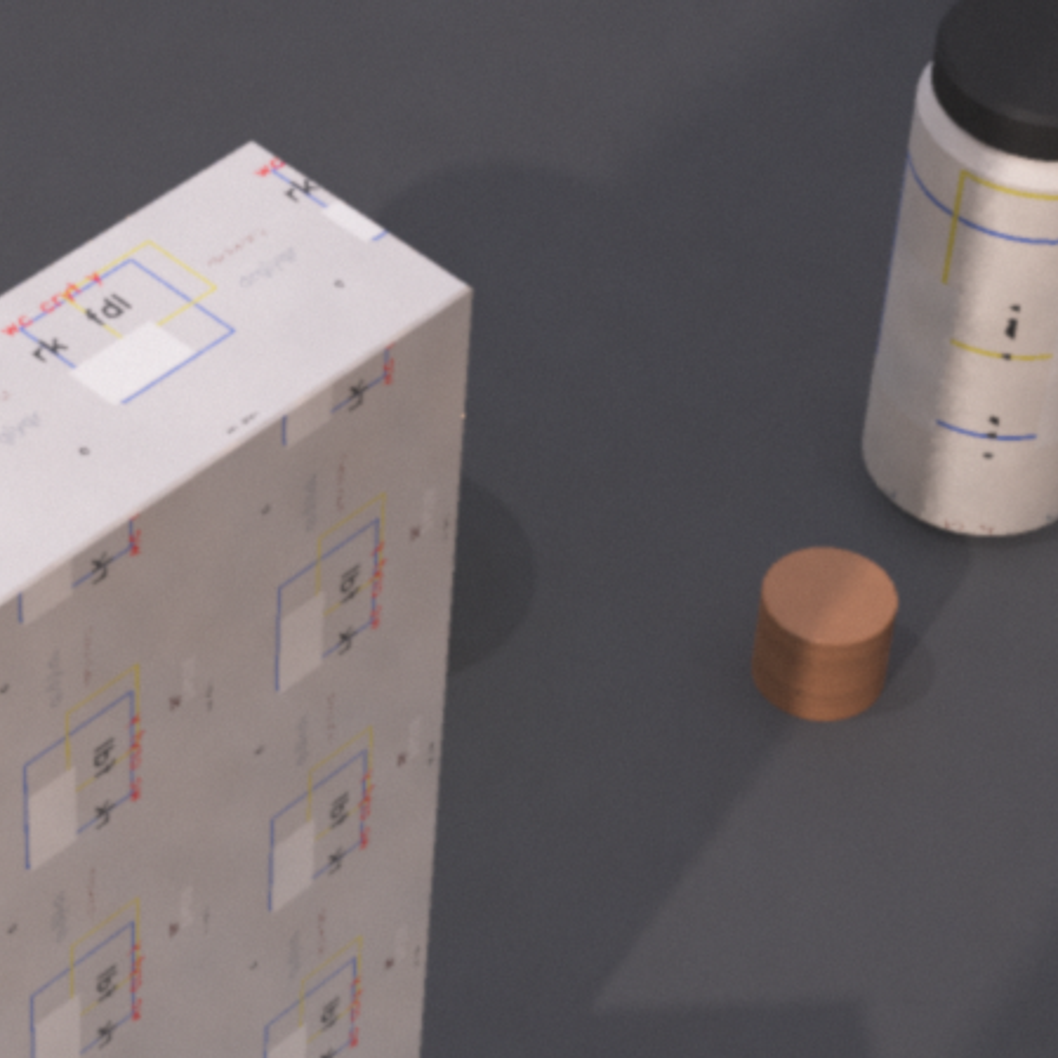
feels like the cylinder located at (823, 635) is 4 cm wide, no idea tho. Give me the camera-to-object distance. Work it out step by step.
Real size ≈ 3.4 cm
Opposite edges: (758, 623), (888, 645)
Apparent size = √((888 - 758)² + (645 - 623)²) = 132 px
Focal length ≈ 4660 px
Distance from the camera = focal length · real size / apparent size = 4660 · 3.4 / 132 = 120.0 cm
